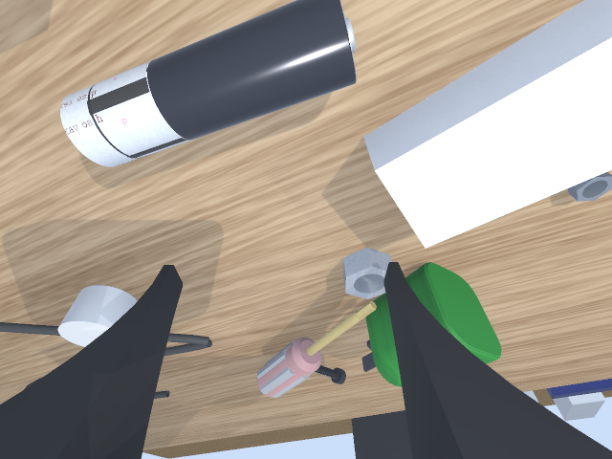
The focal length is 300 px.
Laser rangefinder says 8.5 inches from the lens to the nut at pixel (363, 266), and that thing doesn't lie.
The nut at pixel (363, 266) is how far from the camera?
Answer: From what you told me, 8.5 inches.
